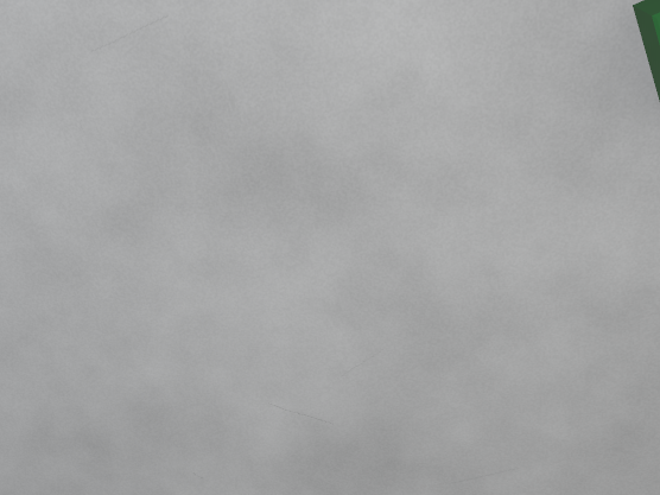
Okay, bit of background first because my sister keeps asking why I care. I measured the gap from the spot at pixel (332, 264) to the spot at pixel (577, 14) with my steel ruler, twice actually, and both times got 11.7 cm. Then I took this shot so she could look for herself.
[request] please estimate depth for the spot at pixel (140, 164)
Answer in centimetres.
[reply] 25.2cm
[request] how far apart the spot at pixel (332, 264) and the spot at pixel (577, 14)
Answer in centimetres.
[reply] 11.7cm
